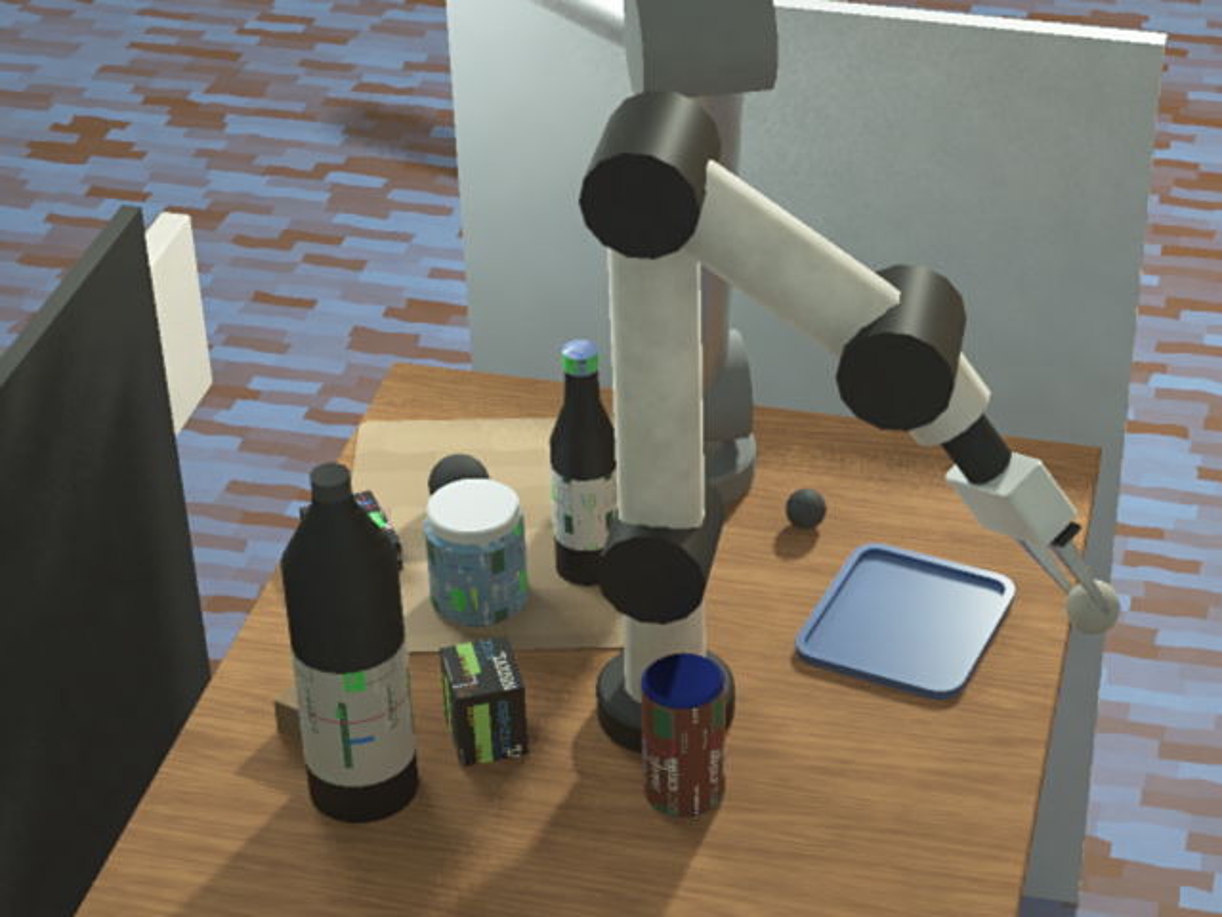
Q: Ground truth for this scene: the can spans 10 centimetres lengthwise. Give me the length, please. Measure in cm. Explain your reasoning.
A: Real span = 10.0 cm (given)
There's nothing to calculate: the length is 10.0 cm.
